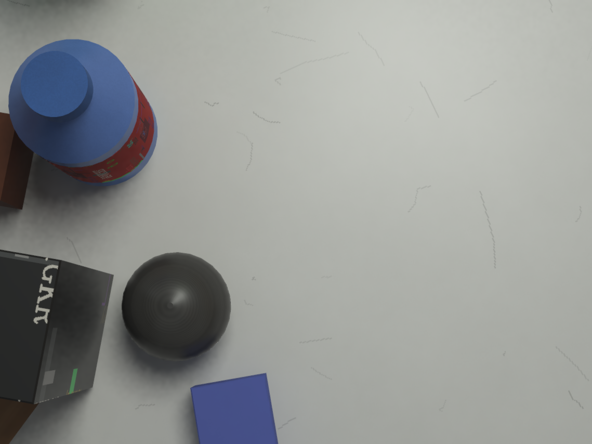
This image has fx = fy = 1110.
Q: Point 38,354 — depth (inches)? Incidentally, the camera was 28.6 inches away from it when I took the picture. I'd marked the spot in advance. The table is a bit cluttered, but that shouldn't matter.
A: 28.6 inches.
